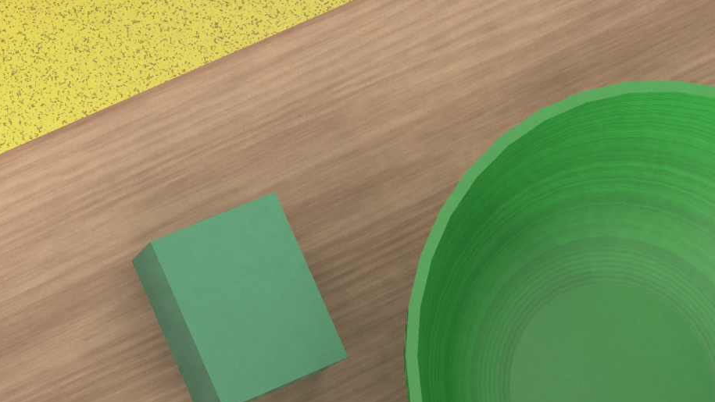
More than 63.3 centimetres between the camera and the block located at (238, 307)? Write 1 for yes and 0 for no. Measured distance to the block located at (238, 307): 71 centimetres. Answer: 1
